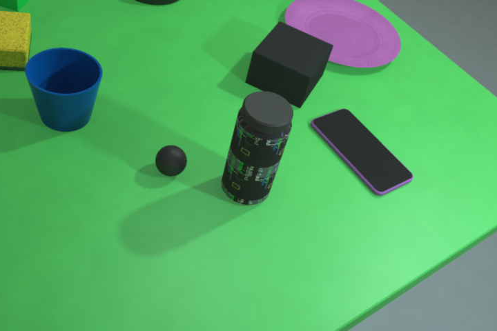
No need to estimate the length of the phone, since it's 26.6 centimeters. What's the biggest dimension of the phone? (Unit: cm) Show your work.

Actual size ~ 26.6 cm (from the question)
No estimate is needed, so the answer is 26.6 cm.
